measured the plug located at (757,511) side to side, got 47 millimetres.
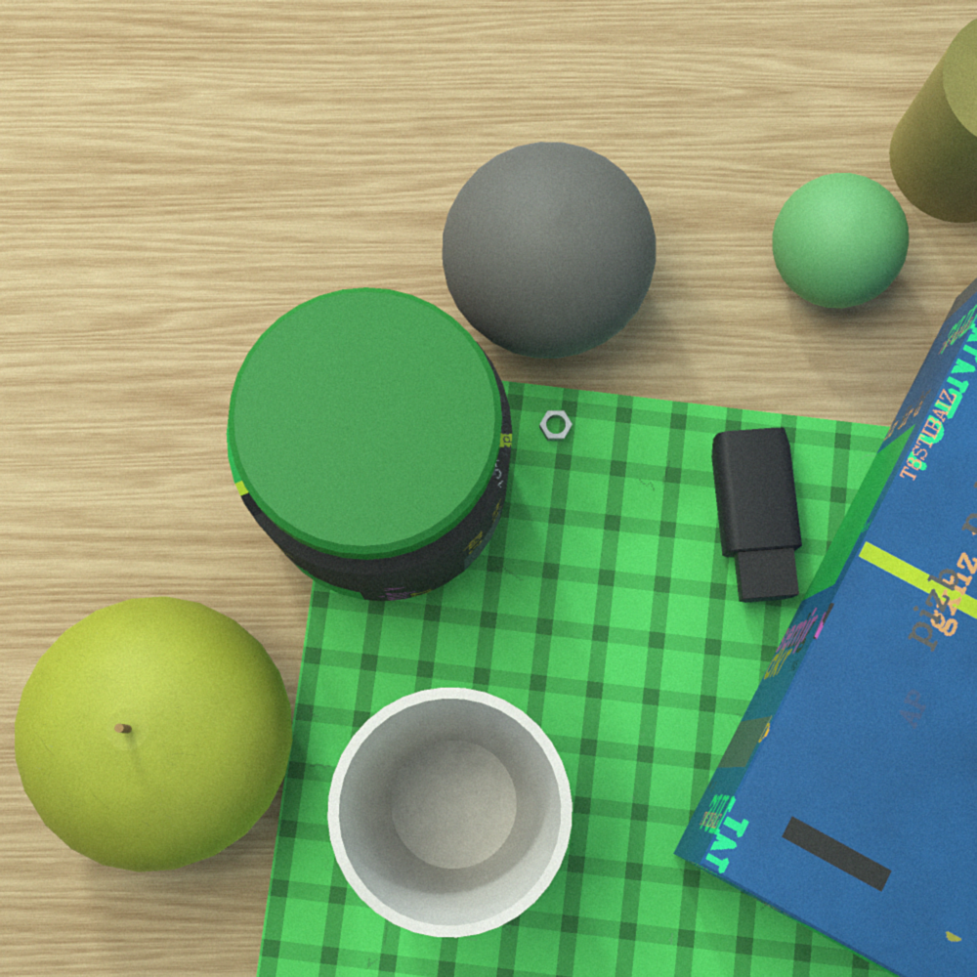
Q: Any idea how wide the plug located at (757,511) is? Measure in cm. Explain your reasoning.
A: Real size = 4.7 cm (your figure)
Answer: 4.7 cm
